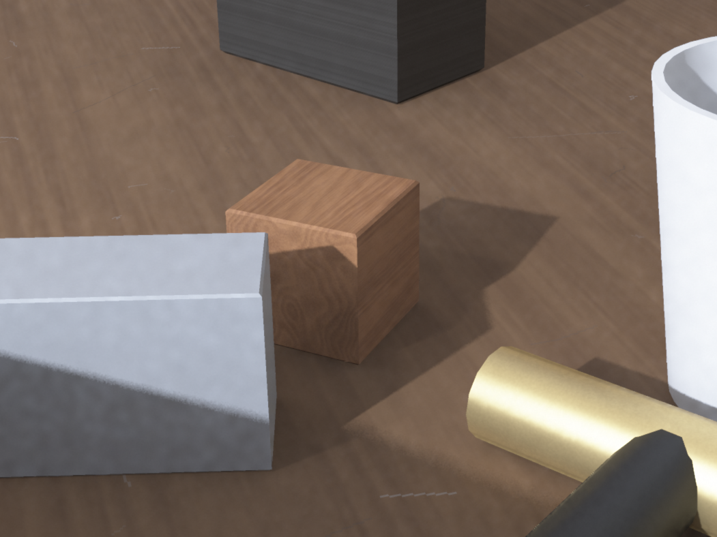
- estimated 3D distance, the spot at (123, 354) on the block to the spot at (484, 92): 0.322 m
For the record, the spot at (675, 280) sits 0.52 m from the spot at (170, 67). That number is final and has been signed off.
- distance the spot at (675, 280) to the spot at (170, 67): 0.52 m
